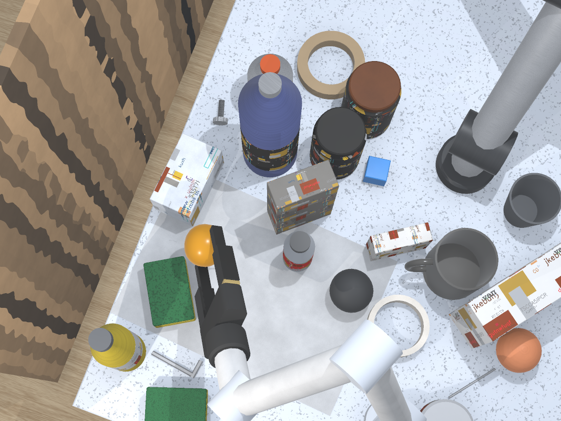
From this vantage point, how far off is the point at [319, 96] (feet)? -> 5 ft
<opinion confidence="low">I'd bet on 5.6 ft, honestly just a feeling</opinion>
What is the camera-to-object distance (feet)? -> 5 ft
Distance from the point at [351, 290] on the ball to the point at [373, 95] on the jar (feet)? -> 1 ft
